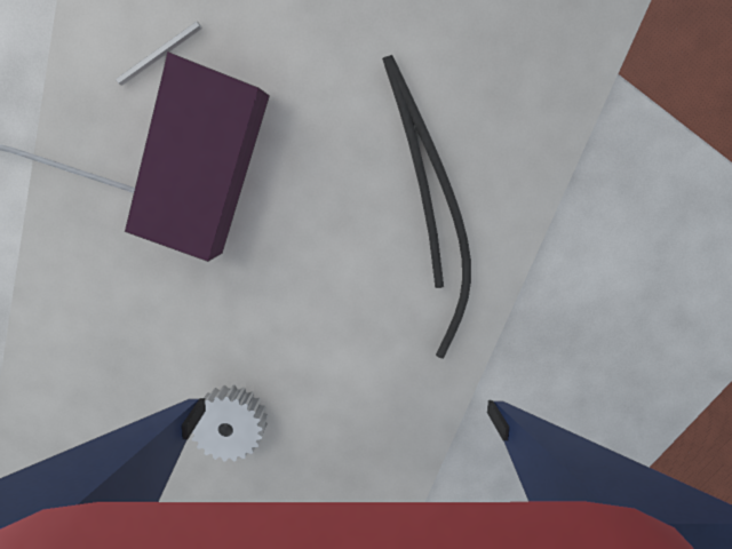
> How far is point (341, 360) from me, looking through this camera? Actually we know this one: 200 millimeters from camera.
200 millimeters
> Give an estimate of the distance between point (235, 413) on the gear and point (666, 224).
roughly 208 millimeters
